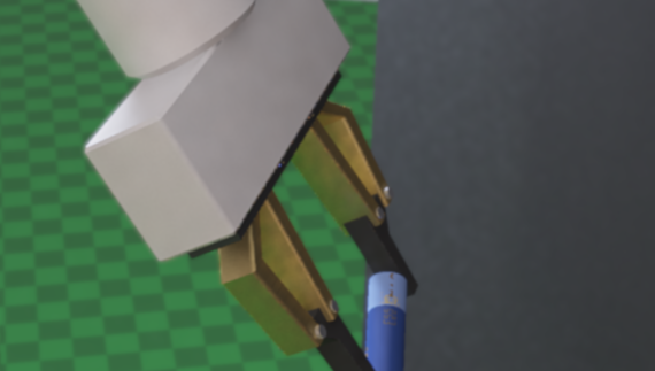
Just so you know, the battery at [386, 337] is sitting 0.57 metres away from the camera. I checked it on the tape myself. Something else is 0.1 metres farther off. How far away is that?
0.67 metres.
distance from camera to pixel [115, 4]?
Approx. 0.505 metres.
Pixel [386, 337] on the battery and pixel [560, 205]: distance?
Approx. 0.08 metres.
